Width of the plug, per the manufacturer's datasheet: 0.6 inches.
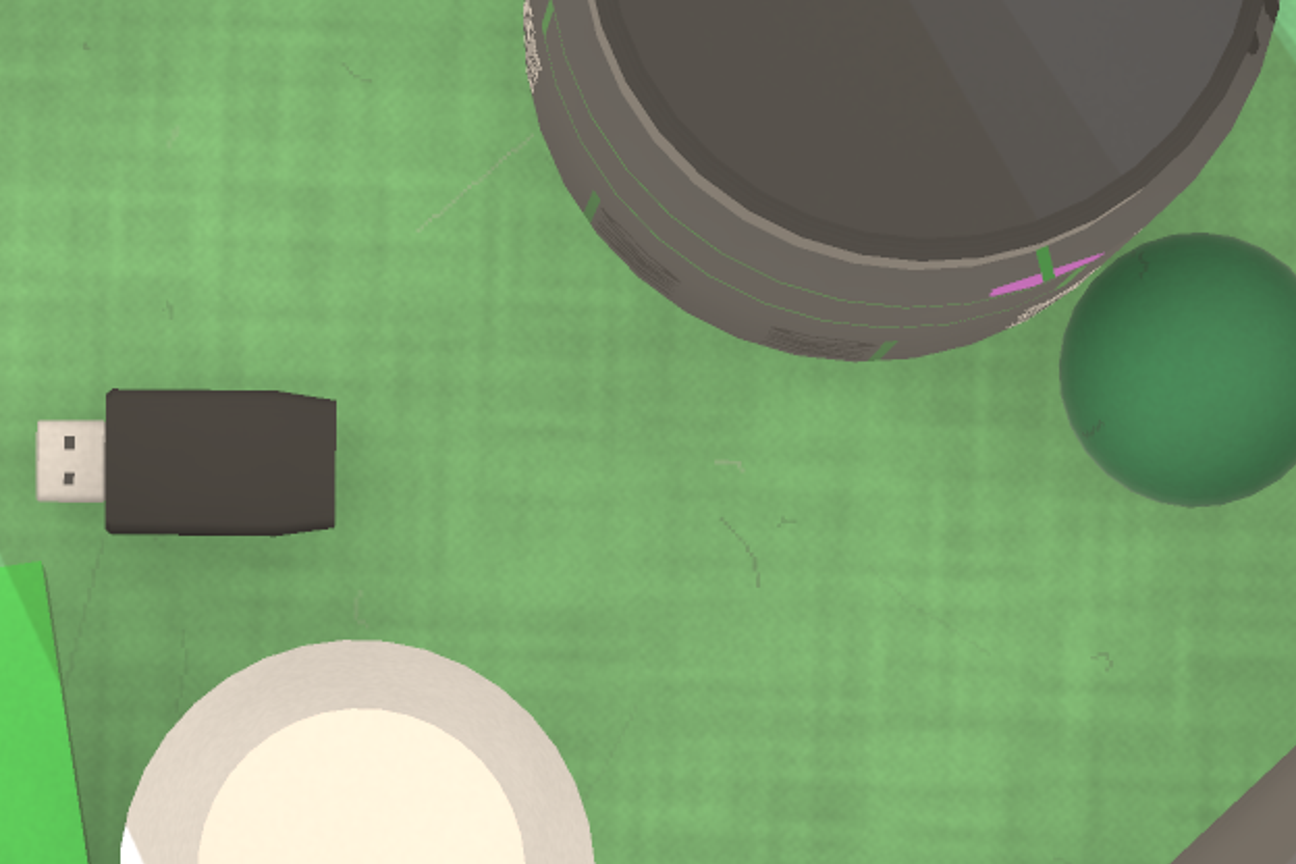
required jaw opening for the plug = 0.6 inches
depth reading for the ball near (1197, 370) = 43.9 inches
